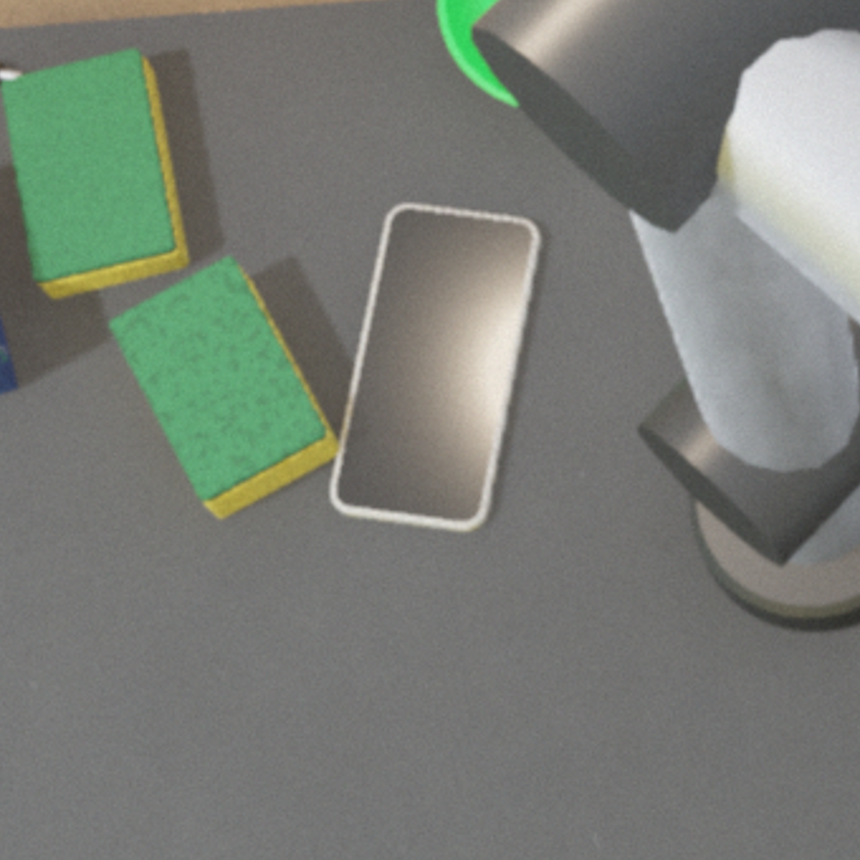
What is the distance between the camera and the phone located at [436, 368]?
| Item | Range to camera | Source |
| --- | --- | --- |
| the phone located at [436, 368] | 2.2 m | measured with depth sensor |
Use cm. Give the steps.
Distance ~ 220.0 cm (from the question)
Answer: 220.0 cm
